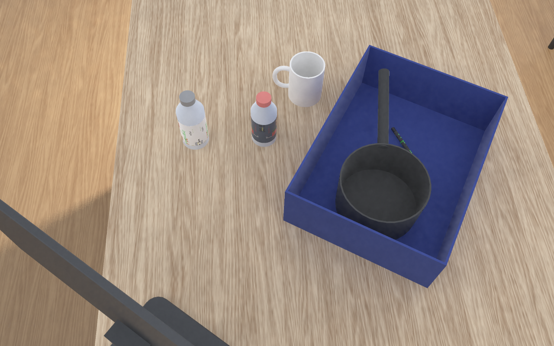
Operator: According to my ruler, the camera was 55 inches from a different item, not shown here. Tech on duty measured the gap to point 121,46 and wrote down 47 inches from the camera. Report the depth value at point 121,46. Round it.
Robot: Based on your figure, 47 inches.
